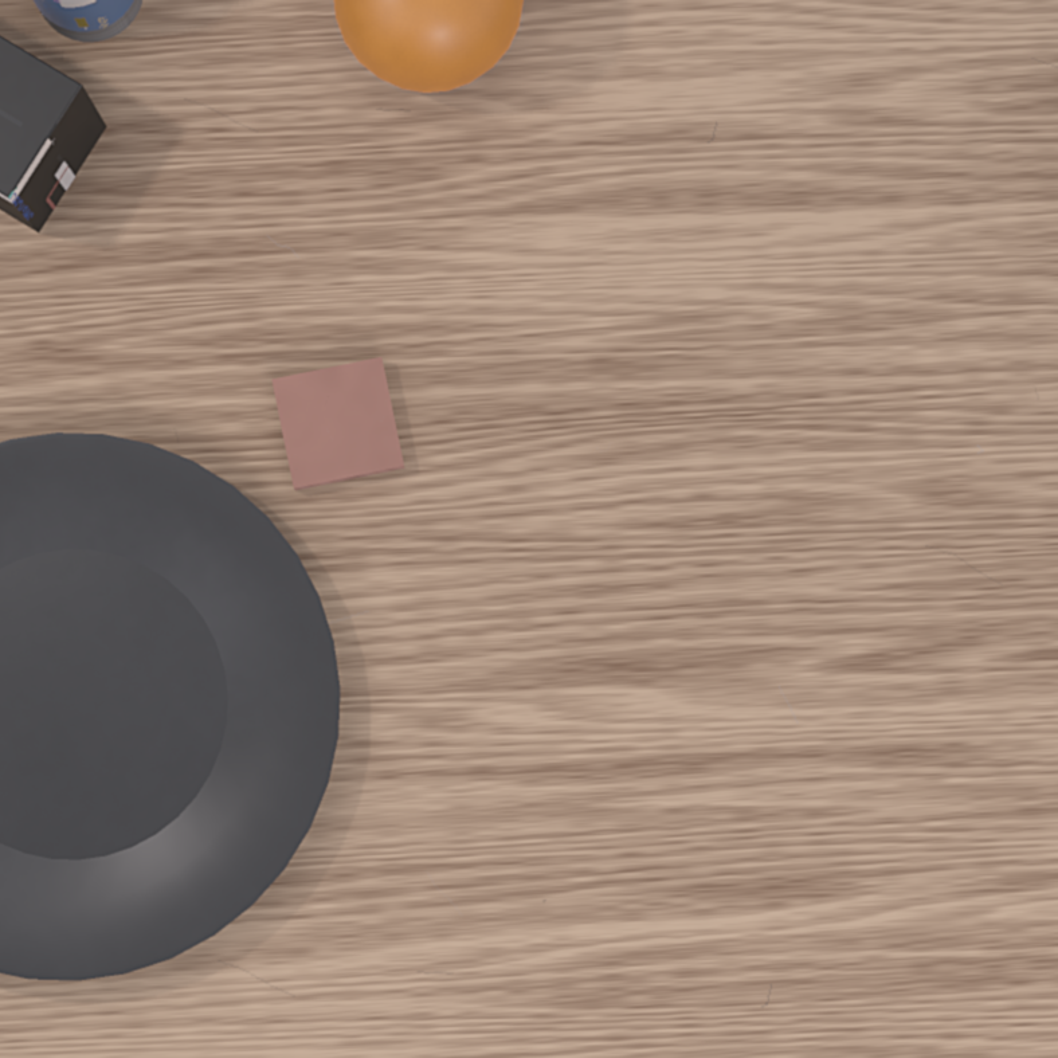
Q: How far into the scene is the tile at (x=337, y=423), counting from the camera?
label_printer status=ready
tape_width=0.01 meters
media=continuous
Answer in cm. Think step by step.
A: Physical size ≈ 4.9 cm
Endpoints: (284, 434), (392, 412)
Size in pixels = √((392 − 284)² + (434 − 412)²) = 110 px
Focal length ≈ 2020 px
Distance = focal length × physical size ÷ size in pixels = 2020 × 4.9 ÷ 110 = 90.0 cm
